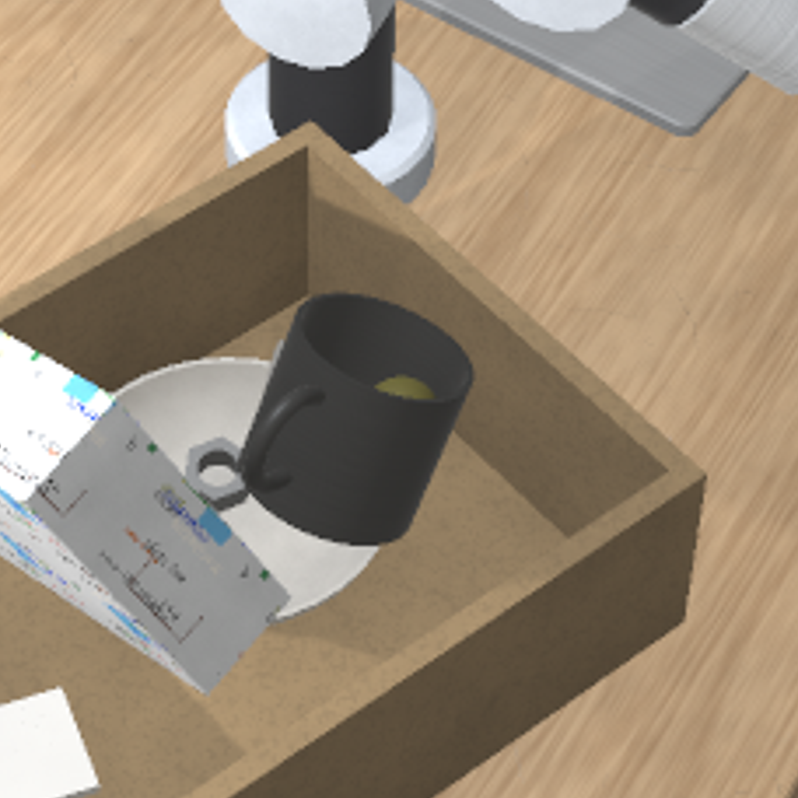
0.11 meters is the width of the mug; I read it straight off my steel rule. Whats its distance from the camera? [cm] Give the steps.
Physical span = 11.0 cm (your figure)
Endpoints: (272, 384), (439, 456)
Span in the image = √((439 - 272)² + (456 - 384)²) = 182 px
Focal length ≈ 3110 px
Depth = focal length × physical span / span in the image = 3110 × 11.0 / 182 = 188.0 cm
